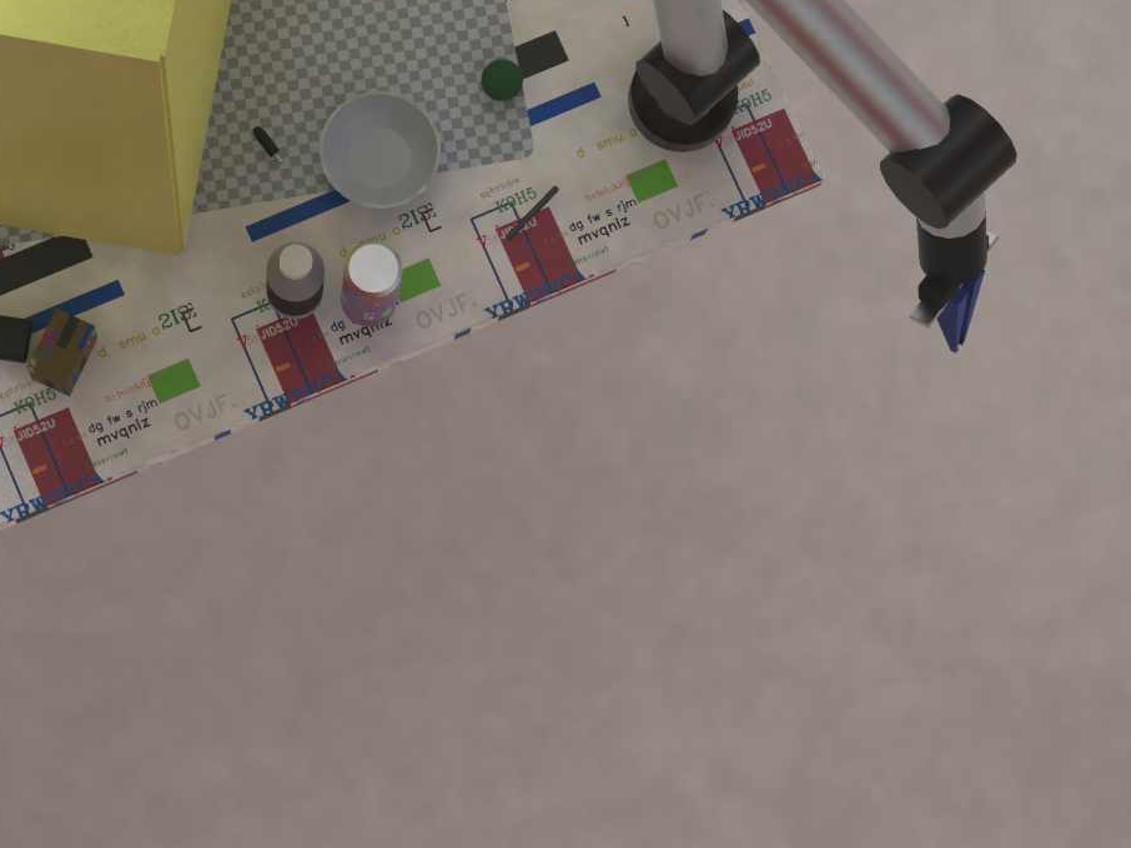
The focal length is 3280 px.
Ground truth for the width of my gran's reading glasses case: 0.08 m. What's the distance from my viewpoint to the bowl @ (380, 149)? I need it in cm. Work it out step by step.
Real span ≈ 11.3 cm
Edges: (320, 149), (440, 149)
Apparent span = 440 − 320 = 120 px
Distance from the camera = focal length × real span ÷ apparent span = 3280 × 11.3 ÷ 120 = 308.9 cm
